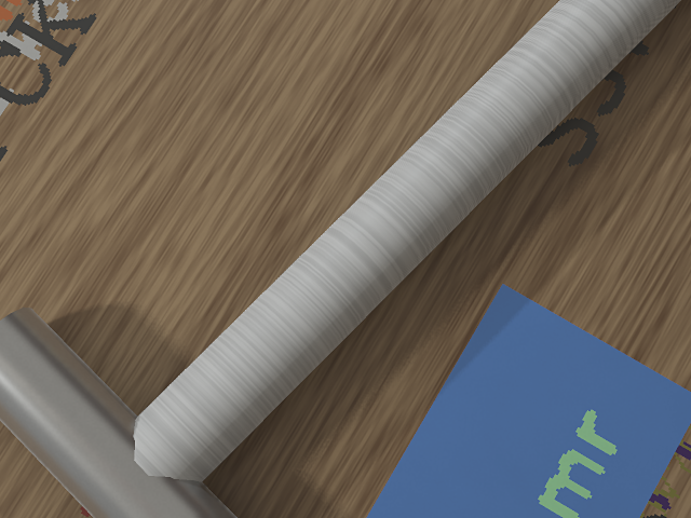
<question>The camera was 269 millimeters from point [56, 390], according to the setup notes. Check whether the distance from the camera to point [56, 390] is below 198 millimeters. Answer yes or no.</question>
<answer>no</answer>
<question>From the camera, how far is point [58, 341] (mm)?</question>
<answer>278 millimeters</answer>
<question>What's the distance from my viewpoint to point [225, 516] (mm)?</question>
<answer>269 millimeters</answer>
